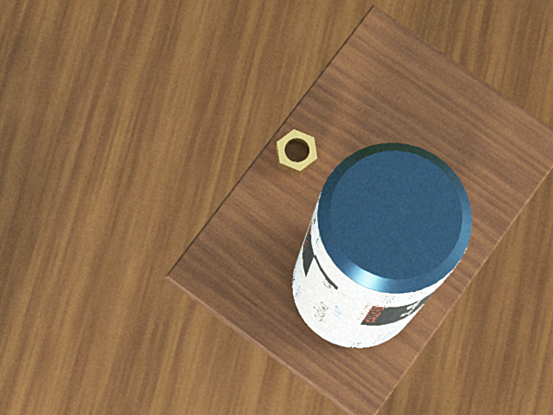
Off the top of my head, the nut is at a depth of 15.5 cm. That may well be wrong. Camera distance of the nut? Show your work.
True size ≈ 1.6 cm
Opposite edges: (278, 155), (315, 149)
Apparent size = √((315 − 278)² + (155 − 149)²) = 37 px
Focal length ≈ 1560 px
Distance from the camera = focal length × true size / apparent size = 1560 × 1.6 / 37 = 67.5 cm
